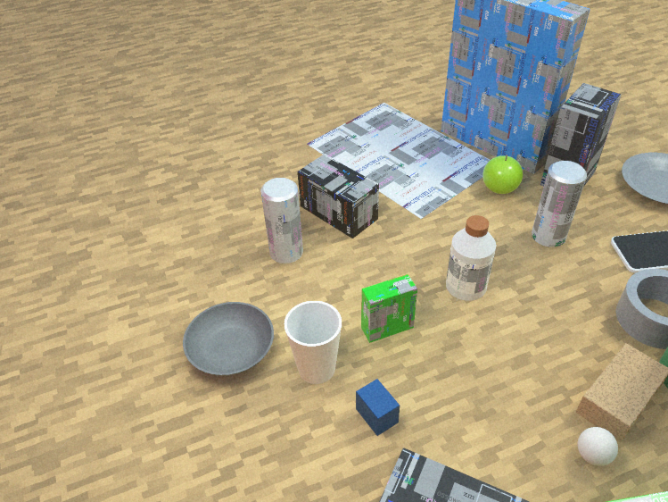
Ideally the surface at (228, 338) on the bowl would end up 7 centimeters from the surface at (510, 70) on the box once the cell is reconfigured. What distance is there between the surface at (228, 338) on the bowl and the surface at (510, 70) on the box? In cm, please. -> 62.8
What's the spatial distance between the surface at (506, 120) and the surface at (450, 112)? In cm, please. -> 11.8
